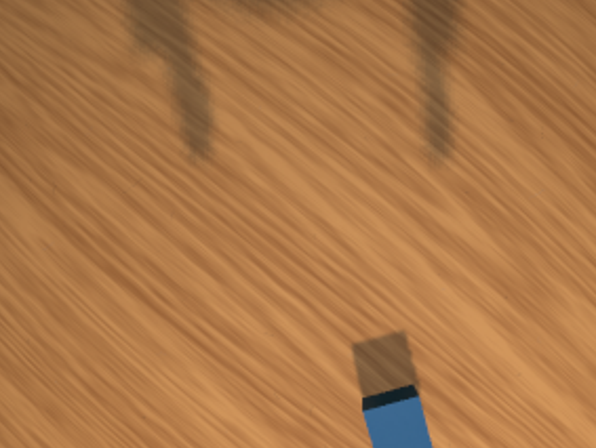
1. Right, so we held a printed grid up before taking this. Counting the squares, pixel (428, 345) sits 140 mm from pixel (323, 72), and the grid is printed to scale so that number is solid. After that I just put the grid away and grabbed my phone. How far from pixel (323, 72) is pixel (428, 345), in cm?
14 cm
